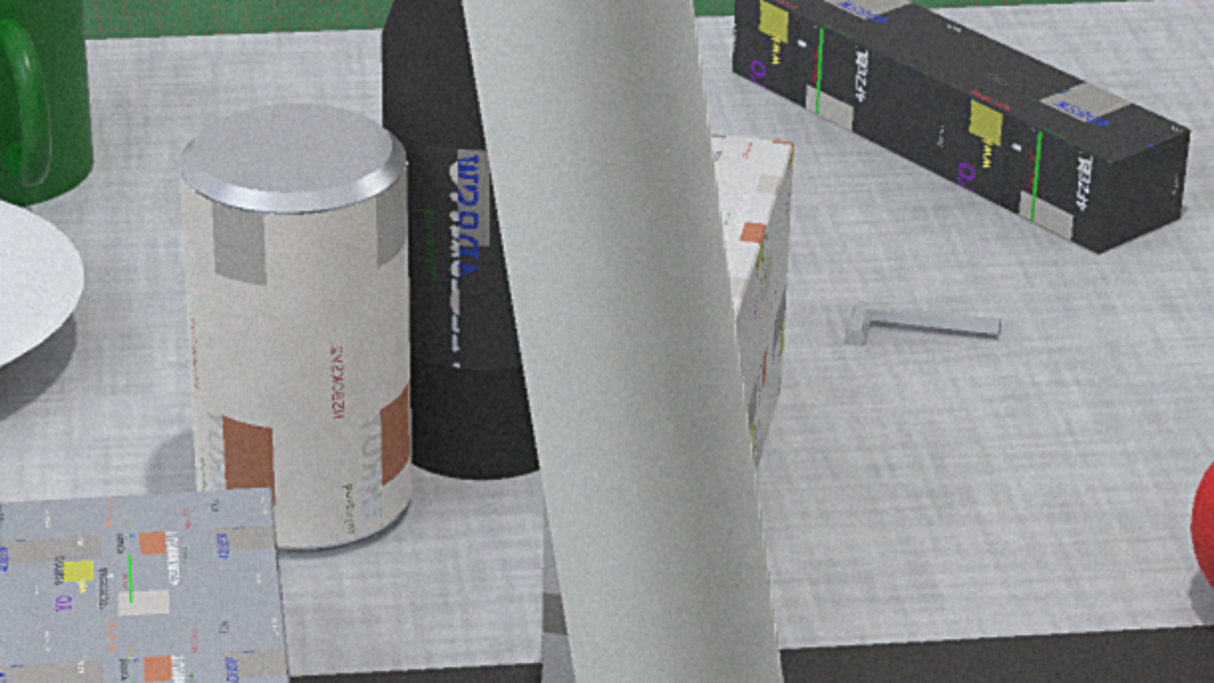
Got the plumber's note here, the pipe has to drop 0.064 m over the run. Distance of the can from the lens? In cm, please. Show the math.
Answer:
True size ≈ 6.5 cm
Opposite edges: (188, 330), (409, 326)
Size in the image = √((409 − 188)² + (330 − 326)²) = 221 px
Focal length ≈ 3380 px
Distance from the camera = focal length × true size ÷ size in the image = 3380 × 6.5 ÷ 221 = 99.4 cm
